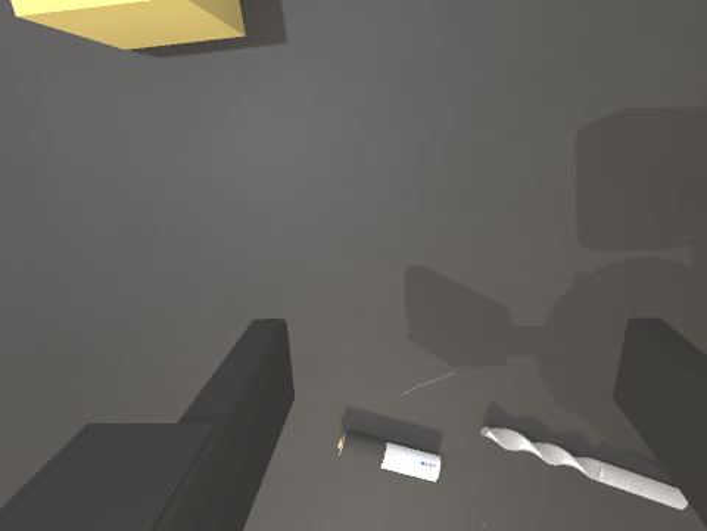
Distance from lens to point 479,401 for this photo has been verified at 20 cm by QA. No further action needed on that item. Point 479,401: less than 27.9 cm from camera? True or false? true
